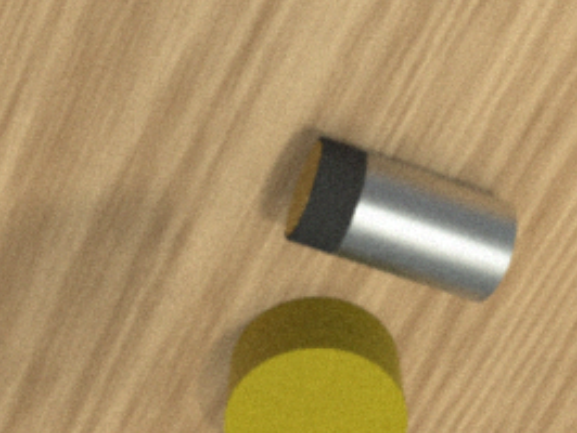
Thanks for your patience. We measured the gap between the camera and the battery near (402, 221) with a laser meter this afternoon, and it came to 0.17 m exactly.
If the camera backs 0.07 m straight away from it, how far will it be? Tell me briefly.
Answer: Going by the figure you gave, it's 0.24 m.
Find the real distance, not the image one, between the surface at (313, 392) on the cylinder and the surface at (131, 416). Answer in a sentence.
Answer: In the real scene, the surface at (313, 392) on the cylinder and the surface at (131, 416) are separated by 0.046 m, point to point.
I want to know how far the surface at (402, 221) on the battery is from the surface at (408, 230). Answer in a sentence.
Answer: A string stretched from the surface at (402, 221) on the battery to the surface at (408, 230) would measure 0.002 m.
